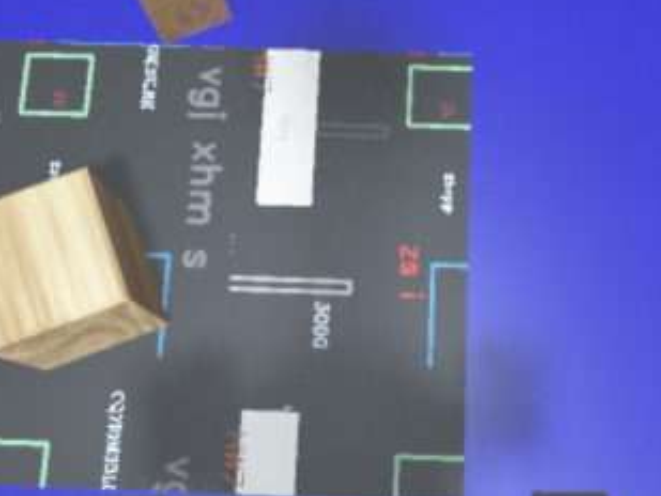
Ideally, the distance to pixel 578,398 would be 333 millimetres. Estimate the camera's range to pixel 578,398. 240 millimetres
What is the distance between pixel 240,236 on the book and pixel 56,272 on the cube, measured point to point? 60 millimetres
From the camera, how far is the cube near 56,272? 214 millimetres
